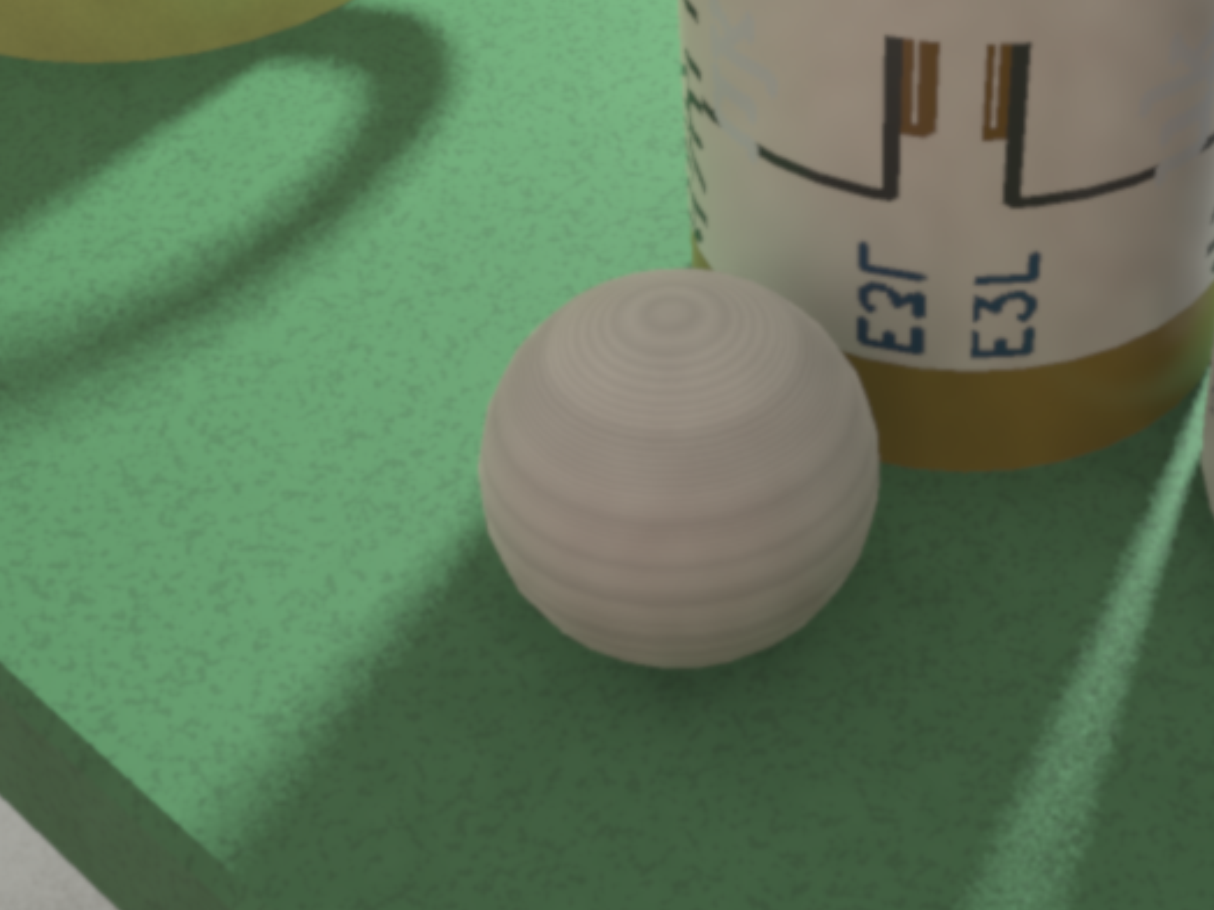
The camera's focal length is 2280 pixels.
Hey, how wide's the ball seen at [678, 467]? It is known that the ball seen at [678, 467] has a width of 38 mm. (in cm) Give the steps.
Actual size = 3.8 cm (given)
No estimate is needed, so the answer is 3.8 cm.
